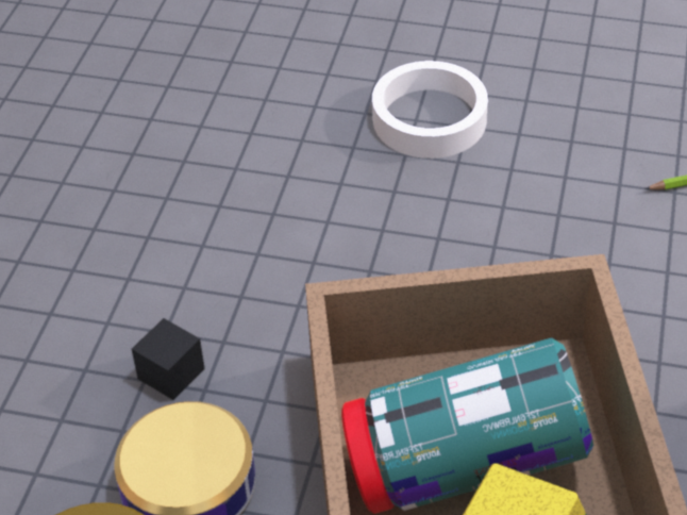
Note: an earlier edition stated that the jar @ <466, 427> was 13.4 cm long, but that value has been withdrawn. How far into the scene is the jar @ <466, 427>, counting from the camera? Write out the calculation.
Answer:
Real size: about 14.1 cm
Opposite edges: (350, 460), (580, 394)
Size in the image = sqrt((580 - 350)^2 + (460 - 394)^2) = 239 px
Focal length: about 1380 px
Depth = focal length * real size / size in the image = 1380 * 14.1 / 239 = 81.4 cm
